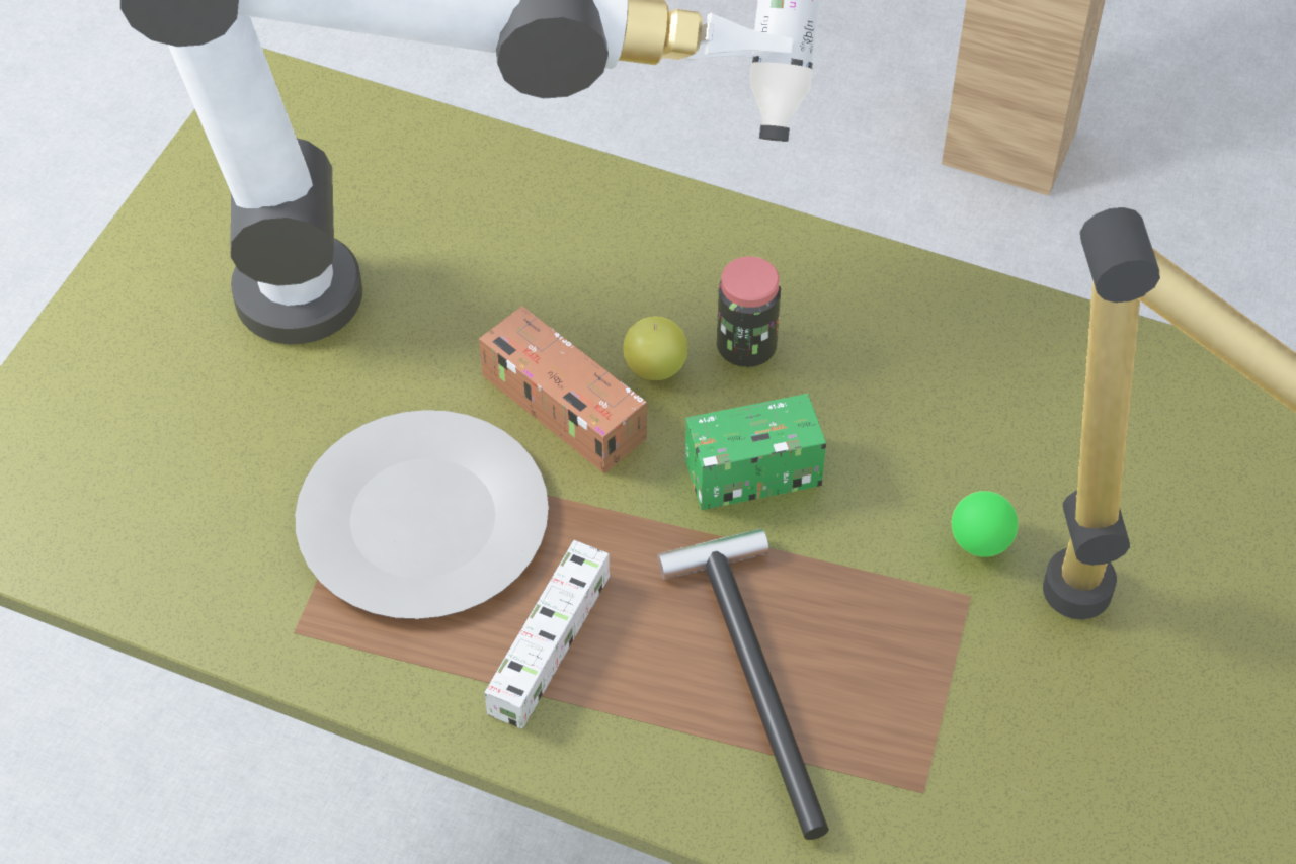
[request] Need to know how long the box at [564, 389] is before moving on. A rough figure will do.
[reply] 0.2 metres
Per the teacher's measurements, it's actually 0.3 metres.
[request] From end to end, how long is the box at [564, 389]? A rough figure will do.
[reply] 0.3 metres
